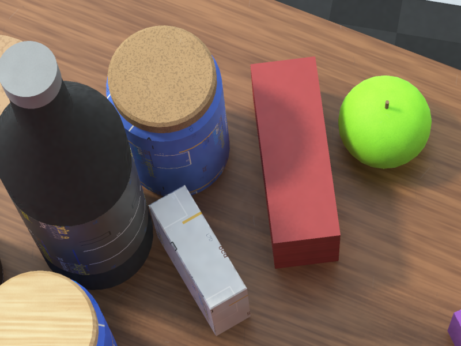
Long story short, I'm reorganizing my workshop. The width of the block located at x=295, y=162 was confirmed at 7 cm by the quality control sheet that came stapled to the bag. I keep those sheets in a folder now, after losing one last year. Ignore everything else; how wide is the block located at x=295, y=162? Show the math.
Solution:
Actual size ≈ 7.0 cm (from the question)
No estimate is needed, so the answer is 7.0 cm.
